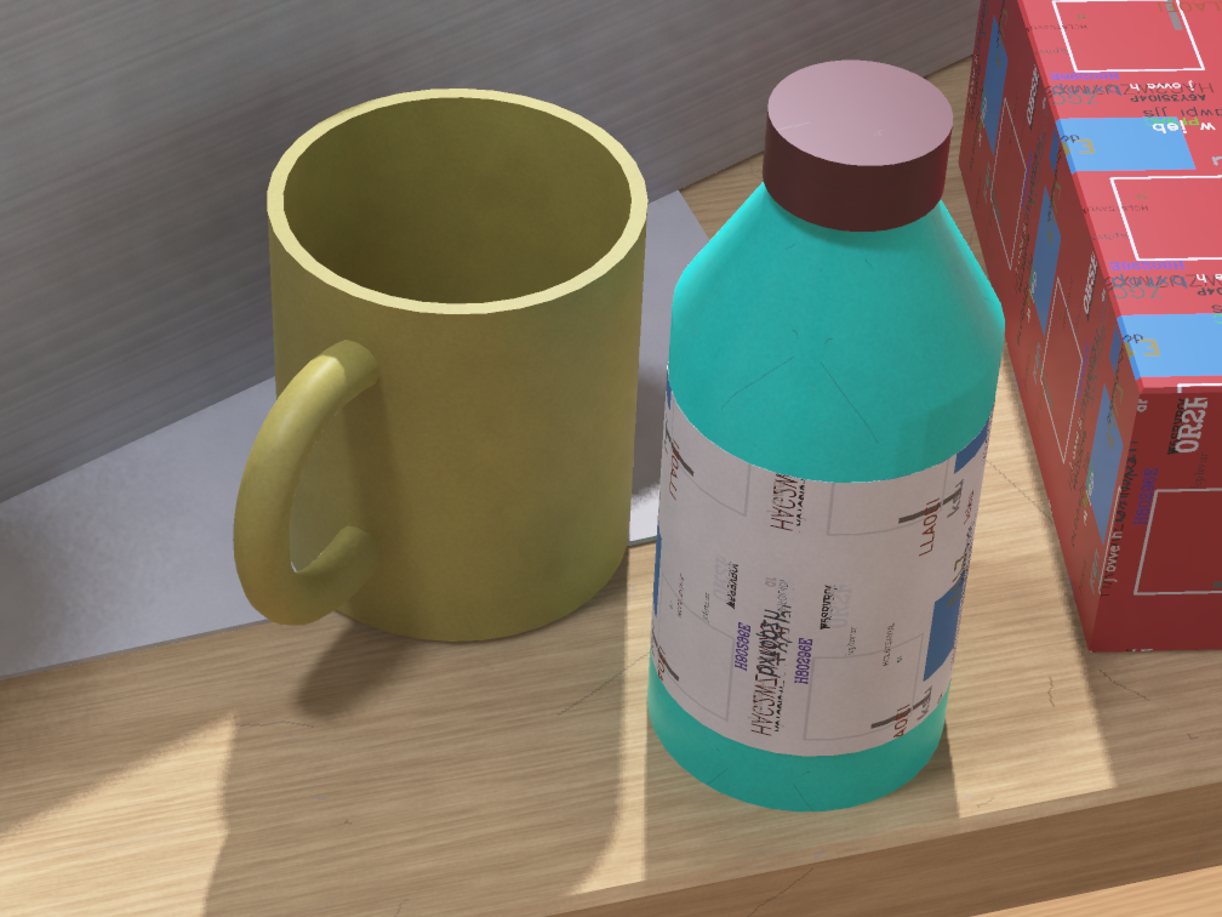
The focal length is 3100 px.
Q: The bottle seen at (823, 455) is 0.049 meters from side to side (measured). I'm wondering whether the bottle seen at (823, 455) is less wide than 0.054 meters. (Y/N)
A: Y
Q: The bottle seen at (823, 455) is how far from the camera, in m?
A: 0.454 meters
